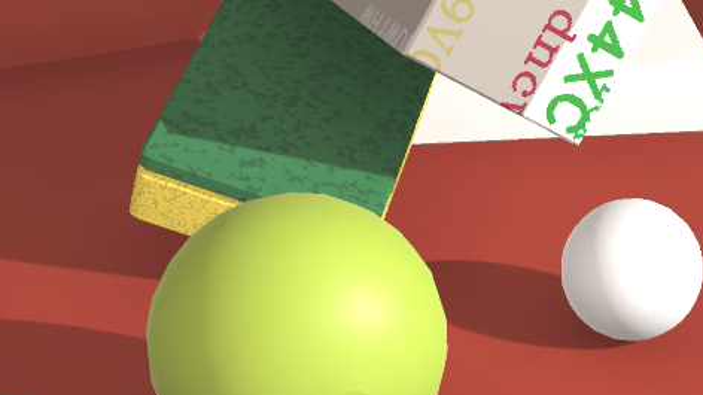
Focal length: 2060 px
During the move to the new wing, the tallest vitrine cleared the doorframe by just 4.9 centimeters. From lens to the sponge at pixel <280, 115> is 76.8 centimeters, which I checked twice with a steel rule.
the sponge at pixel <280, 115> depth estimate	76.8 centimeters
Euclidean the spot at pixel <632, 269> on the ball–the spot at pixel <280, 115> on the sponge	15.2 centimeters
